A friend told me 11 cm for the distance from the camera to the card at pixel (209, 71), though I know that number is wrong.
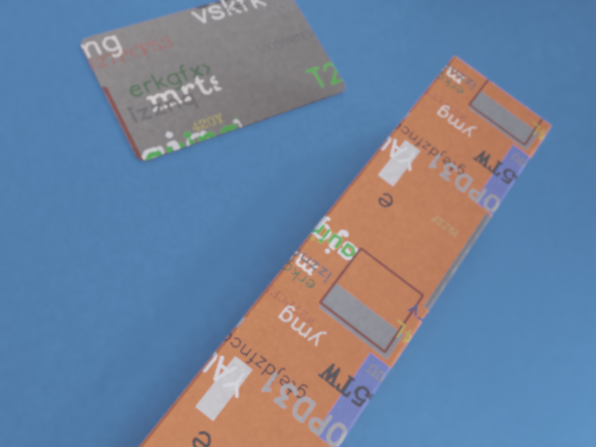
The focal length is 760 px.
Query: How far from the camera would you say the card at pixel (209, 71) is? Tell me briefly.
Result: The camera is 28.3 cm from the card at pixel (209, 71).
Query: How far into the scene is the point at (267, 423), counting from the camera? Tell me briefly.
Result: Roughly 19.3 cm from the viewpoint.
